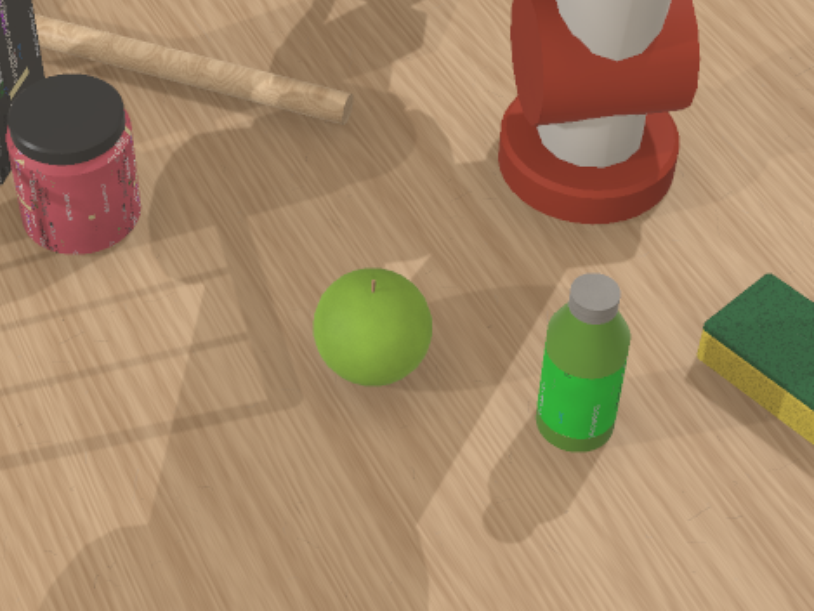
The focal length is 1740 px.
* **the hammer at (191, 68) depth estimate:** 136 cm
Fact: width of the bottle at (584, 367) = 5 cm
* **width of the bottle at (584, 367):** 5 cm
